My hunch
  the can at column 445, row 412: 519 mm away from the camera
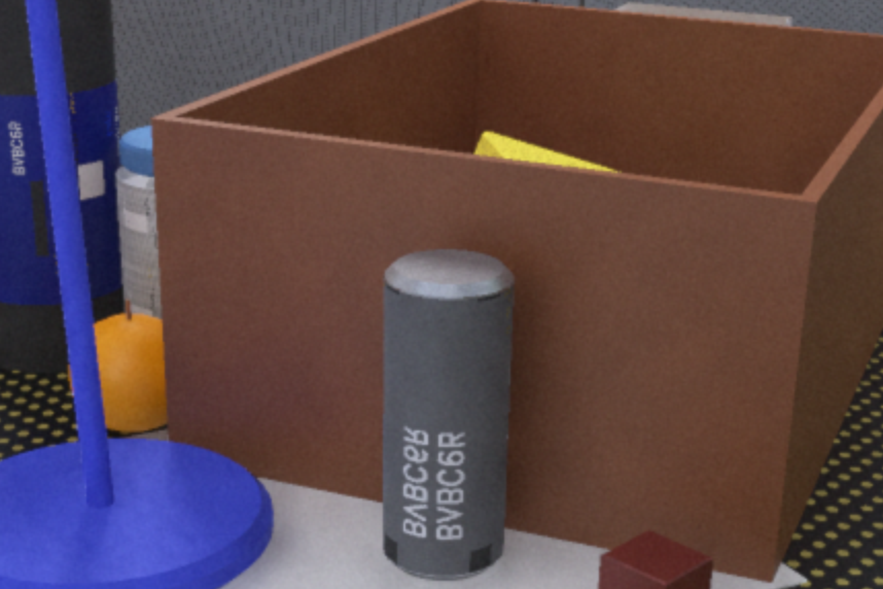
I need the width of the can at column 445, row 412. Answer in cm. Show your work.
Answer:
Depth ≈ 64.5 cm
Opposite edges: (383, 414), (507, 414)
Size in pixels = 507 - 383 = 124 px
Focal length ≈ 1560 px
Actual size = depth · size in pixels / focal length = 64.5 · 124 / 1560 = 5.1 cm
